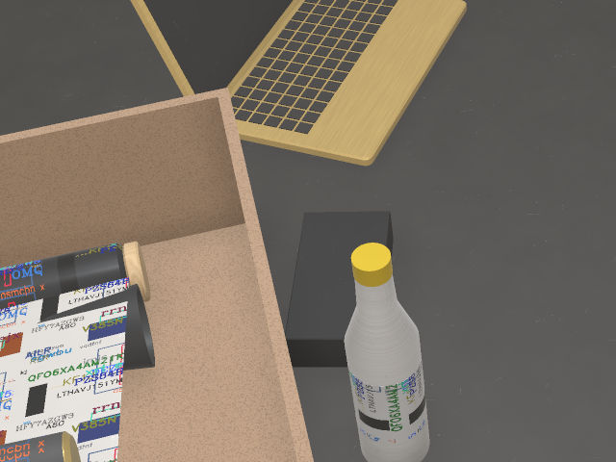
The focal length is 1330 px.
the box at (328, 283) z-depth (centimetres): 125
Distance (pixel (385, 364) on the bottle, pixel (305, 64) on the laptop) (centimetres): 59
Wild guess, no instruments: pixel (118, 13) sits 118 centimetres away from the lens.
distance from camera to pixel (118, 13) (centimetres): 169
